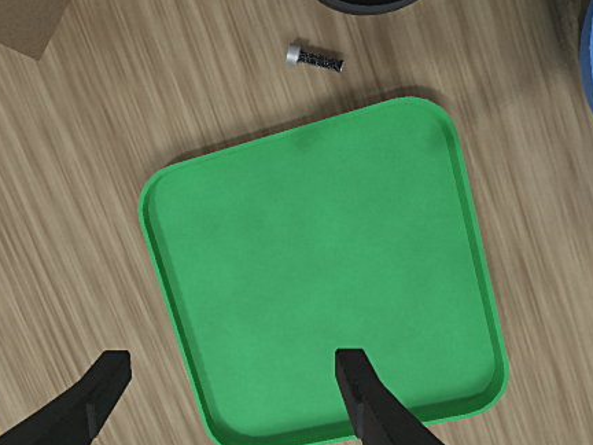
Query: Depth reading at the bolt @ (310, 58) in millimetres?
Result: ~227 millimetres
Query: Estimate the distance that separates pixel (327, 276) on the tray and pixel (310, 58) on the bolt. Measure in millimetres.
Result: ~139 millimetres
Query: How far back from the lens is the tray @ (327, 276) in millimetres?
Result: ~252 millimetres
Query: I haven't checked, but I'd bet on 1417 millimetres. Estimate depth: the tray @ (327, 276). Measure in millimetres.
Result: ~252 millimetres
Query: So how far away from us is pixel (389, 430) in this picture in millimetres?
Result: ~82 millimetres
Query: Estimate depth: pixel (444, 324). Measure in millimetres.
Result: ~259 millimetres
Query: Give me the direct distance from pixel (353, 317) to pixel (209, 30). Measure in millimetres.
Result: ~211 millimetres
